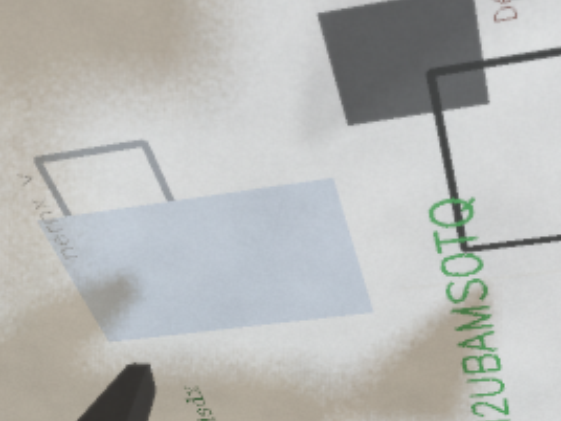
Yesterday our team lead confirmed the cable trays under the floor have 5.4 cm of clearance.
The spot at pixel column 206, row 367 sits 20.9 cm from the camera.
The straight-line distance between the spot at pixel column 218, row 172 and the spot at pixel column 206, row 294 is 3.7 cm.
